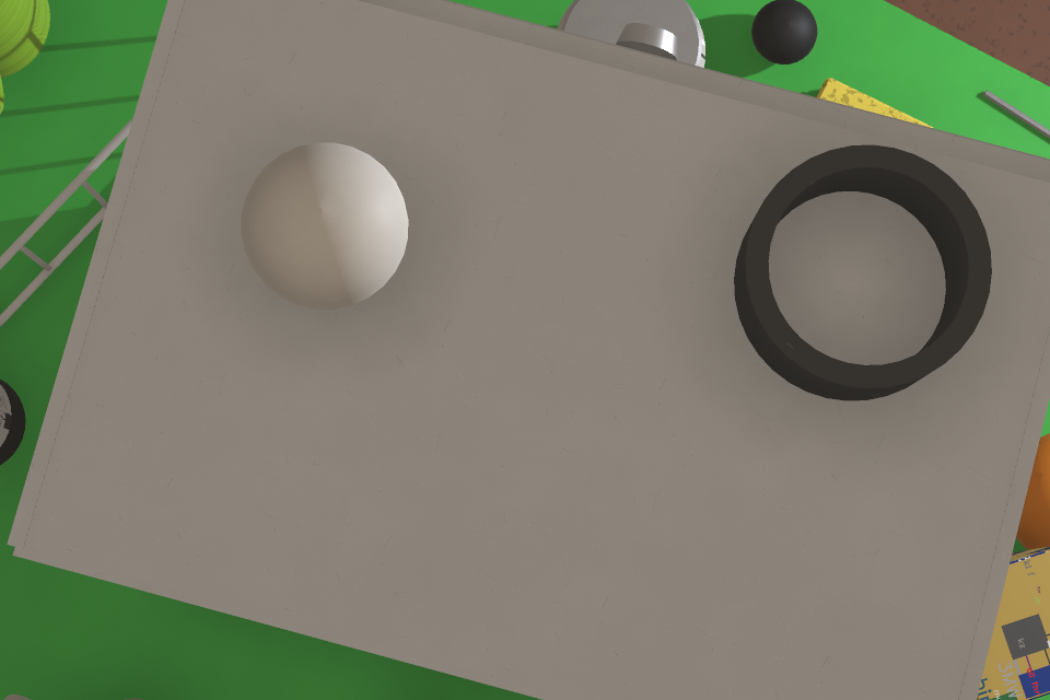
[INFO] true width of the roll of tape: 0.1 metres
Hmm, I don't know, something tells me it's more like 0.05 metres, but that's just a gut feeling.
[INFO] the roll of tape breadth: 0.1 metres
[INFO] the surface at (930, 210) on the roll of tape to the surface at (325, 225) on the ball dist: 0.24 metres
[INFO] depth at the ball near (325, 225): 0.87 metres
